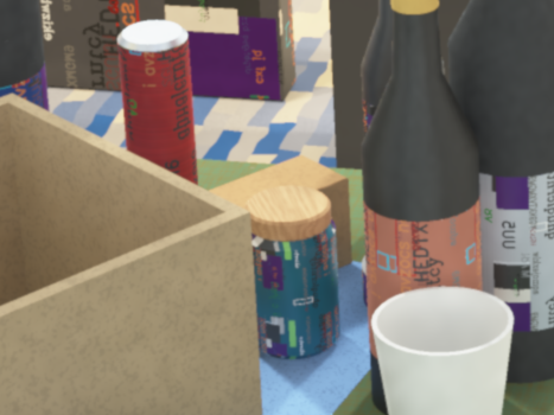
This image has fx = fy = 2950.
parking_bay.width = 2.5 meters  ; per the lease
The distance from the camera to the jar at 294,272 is 2 meters.
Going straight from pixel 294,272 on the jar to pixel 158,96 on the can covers 0.27 meters.
